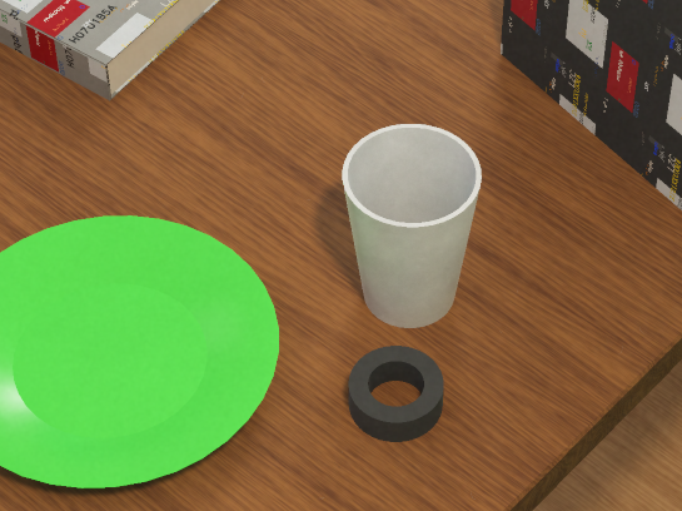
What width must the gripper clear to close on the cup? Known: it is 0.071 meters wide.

0.071 meters

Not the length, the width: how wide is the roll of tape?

roughly 0.056 meters

